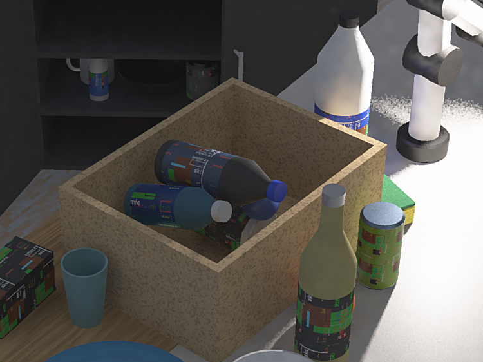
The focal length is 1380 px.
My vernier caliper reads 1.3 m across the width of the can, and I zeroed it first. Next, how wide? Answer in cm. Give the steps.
1.3 m can't be right, so I'll go by the picture.
Depth ≈ 204.0 cm
Edges: (357, 243), (401, 247)
Apparent size = √((401 - 357)² + (247 - 243)²) = 44 px
True size = depth × apparent size / focal length = 204.0 × 44 / 1380 = 6.5 cm
